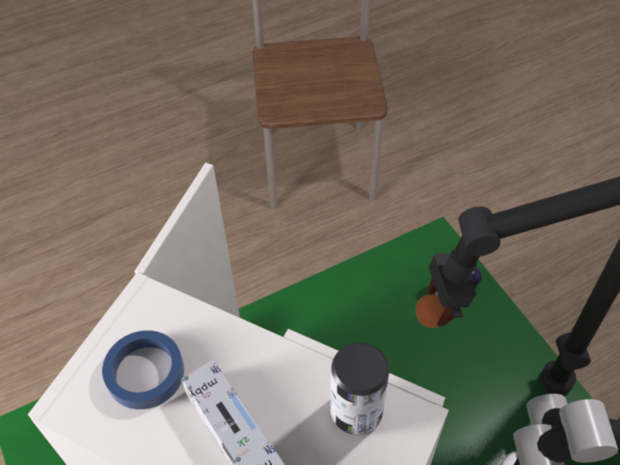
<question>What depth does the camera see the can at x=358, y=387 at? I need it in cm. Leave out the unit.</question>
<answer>82.3</answer>
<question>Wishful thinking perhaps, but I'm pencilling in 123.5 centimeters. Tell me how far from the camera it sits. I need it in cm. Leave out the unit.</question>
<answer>82.3</answer>
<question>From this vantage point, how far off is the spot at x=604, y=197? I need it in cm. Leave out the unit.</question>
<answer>115.9</answer>
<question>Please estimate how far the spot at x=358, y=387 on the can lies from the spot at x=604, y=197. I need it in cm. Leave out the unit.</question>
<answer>57.3</answer>
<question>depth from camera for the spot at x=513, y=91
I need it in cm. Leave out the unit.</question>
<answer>320.2</answer>
